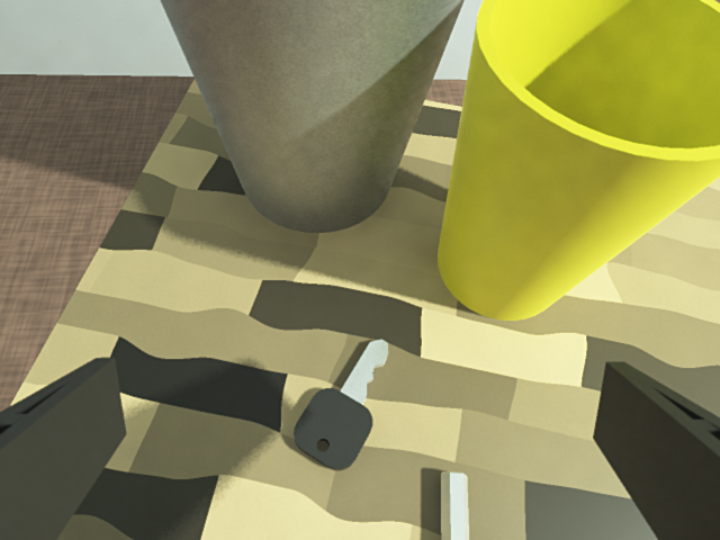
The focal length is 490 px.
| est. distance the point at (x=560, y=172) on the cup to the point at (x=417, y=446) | 9.5 cm. |
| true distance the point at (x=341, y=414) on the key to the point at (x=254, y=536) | 4.2 cm. |
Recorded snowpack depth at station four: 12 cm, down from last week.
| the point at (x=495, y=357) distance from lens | 17.2 cm. |
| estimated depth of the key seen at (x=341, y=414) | 15.5 cm. |
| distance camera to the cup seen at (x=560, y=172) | 10.4 cm. |
